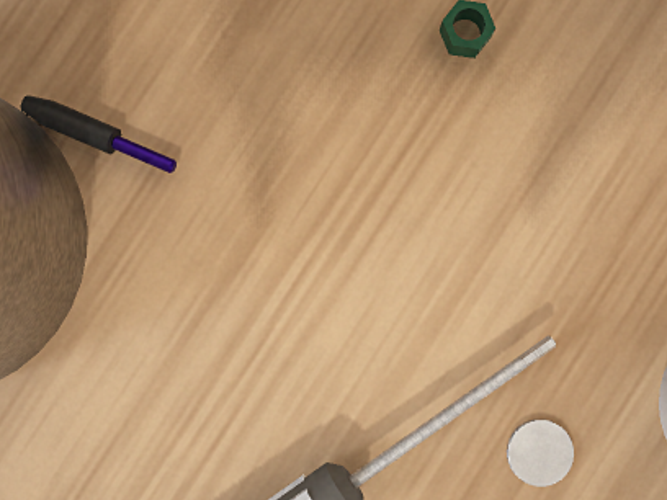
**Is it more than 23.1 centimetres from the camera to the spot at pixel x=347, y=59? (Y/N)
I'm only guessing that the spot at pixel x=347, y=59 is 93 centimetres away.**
N

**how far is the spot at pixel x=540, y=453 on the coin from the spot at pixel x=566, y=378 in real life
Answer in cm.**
about 2.2 centimetres

